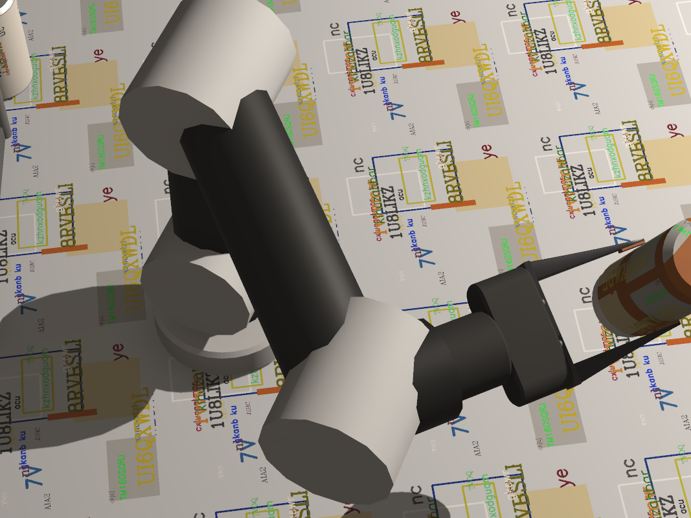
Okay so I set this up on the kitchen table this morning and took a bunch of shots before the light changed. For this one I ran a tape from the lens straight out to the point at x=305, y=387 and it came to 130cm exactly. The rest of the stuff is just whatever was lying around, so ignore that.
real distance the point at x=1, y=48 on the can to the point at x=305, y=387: 68cm
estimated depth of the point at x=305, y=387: 130cm
